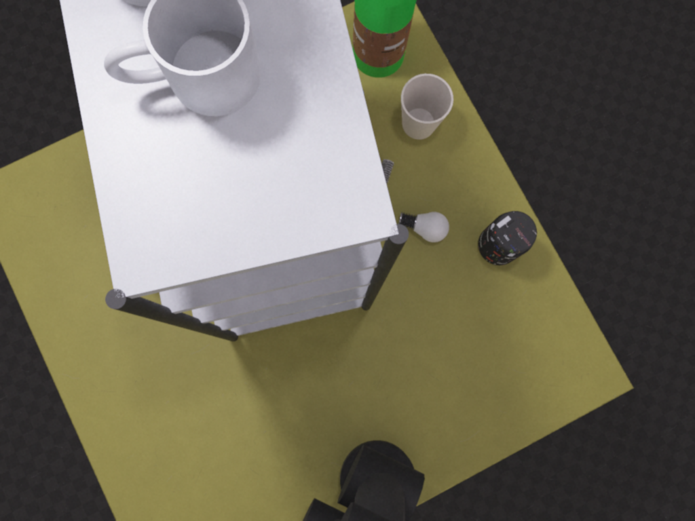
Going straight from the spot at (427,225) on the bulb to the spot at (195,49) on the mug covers 61 centimeters.
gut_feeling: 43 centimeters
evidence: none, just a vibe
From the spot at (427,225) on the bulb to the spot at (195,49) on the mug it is 61 centimeters.
